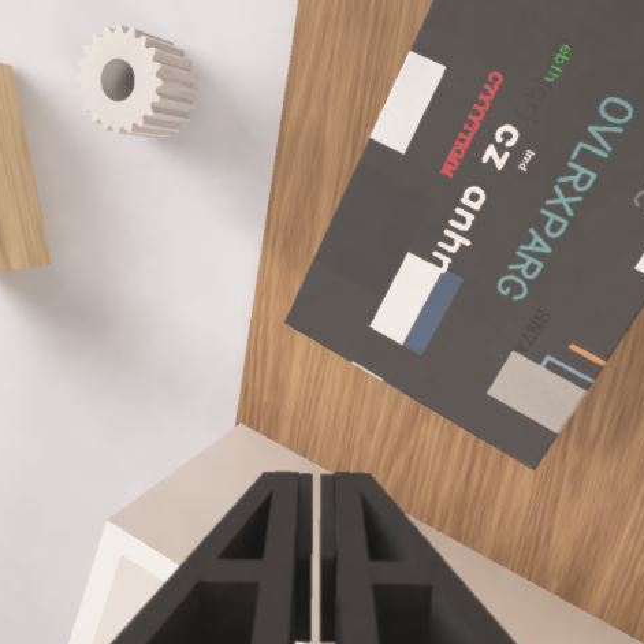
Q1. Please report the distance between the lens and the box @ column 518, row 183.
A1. 16.4 centimetres

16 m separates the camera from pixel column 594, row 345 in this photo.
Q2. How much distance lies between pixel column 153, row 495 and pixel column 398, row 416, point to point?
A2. 8.6 centimetres

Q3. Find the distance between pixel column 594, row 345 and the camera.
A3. I think there's been a mix-up: it looks like 16.5 centimetres, not 16 m.

